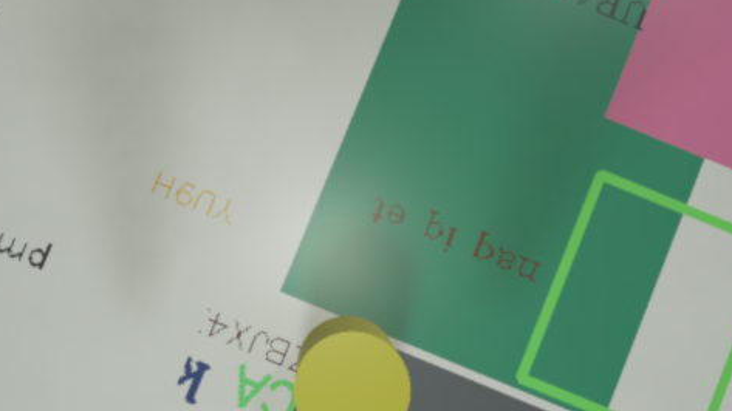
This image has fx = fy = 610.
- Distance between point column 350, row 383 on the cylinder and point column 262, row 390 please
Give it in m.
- My estimate is 0.038 meters.
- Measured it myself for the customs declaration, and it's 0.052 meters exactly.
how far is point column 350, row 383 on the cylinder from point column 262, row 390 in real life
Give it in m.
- I get 0.052 meters.
